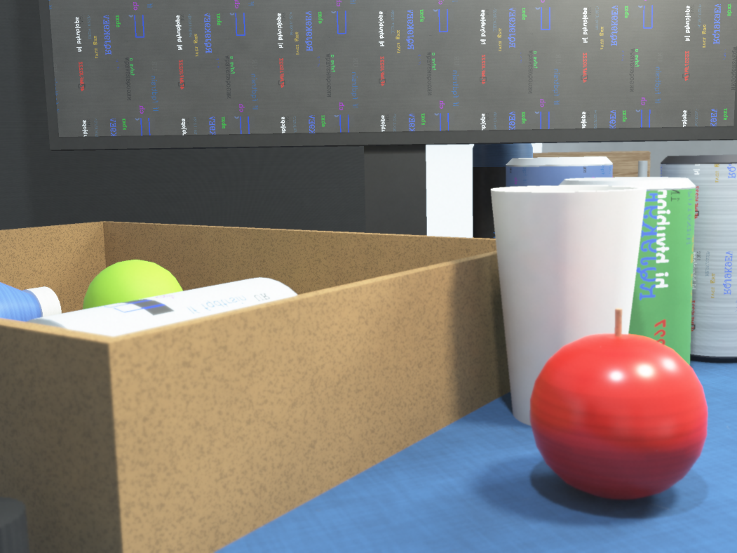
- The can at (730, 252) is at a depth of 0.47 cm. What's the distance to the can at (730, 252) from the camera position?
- It looks closer to 0.471m, so I'd double-check that 0.47 cm.
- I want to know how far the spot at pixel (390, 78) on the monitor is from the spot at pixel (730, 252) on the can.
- 0.35m.
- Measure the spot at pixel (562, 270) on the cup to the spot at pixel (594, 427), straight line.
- 0.098m.
